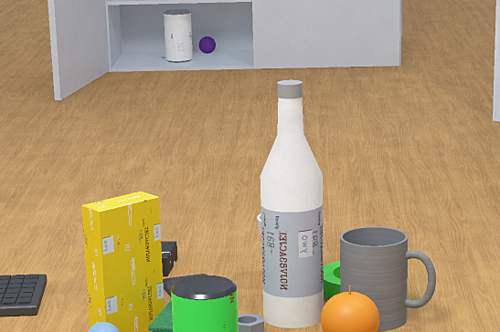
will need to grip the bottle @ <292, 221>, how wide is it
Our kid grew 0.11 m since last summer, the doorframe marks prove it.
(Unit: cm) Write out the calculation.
Depth ≈ 173.8 cm
Endpoints: (260, 204), (322, 203)
Size in the image = √((322 - 260)² + (204 - 203)²) = 62 px
Focal length ≈ 1430 px
Real size = depth × size in the image / focal length = 173.8 × 62 / 1430 = 7.5 cm
